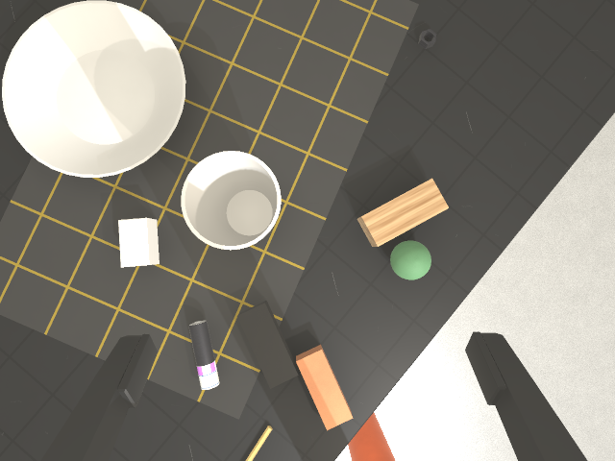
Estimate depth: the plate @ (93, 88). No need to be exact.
14 inches
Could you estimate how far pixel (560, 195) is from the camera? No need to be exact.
48 inches
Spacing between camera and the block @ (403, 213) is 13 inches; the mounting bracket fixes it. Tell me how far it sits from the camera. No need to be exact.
13 inches
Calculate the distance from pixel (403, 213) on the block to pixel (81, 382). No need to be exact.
14 inches
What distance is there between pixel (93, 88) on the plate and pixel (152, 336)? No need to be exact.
10 inches
